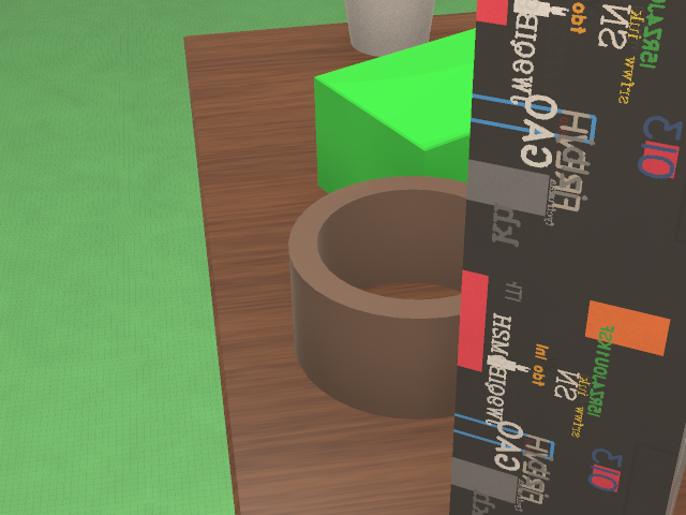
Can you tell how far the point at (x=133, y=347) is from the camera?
About 143.1 centimeters
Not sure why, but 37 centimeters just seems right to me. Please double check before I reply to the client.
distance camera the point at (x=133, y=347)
About 143.1 centimeters
